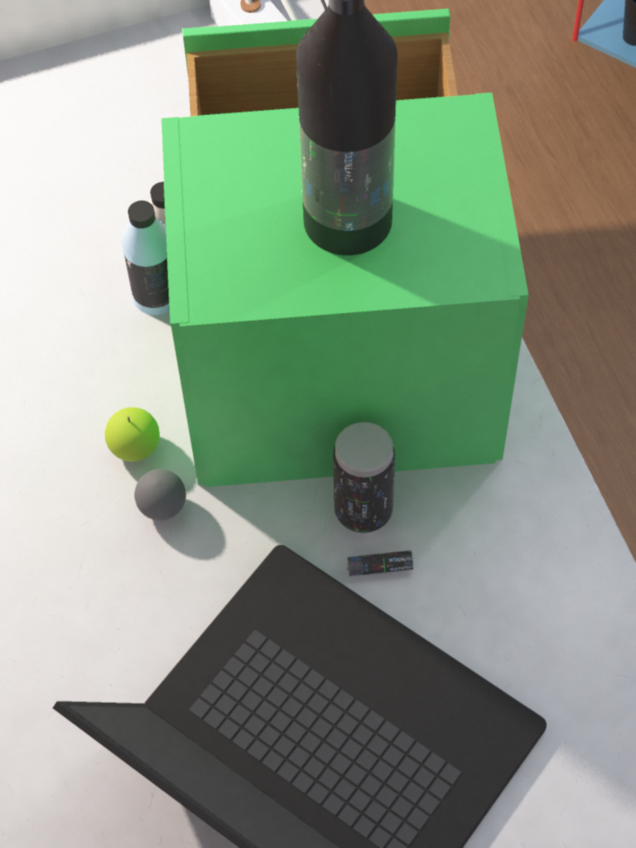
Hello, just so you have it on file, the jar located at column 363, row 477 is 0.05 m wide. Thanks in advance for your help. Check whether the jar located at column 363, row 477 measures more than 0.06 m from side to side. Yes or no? No
